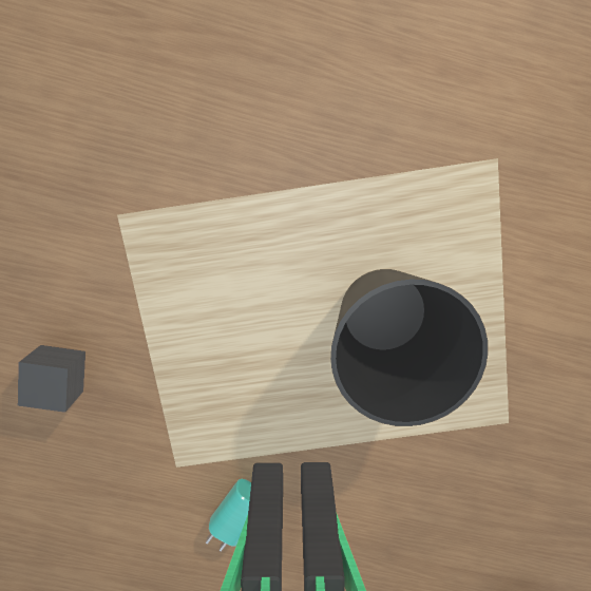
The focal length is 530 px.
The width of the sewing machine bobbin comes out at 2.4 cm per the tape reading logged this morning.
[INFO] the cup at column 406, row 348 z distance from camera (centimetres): 38
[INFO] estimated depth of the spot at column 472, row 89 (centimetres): 35
